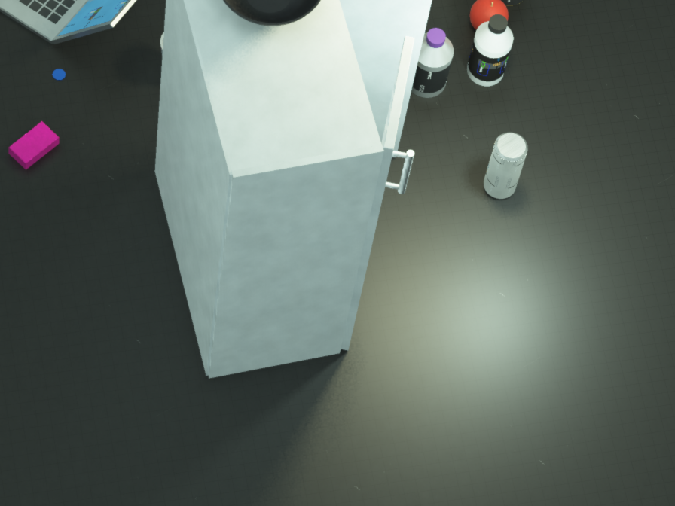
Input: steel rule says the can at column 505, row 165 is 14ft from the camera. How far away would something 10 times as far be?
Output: That would be 140ft.
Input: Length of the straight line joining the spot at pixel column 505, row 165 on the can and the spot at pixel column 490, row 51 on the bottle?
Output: Straight line: 0.7ft.
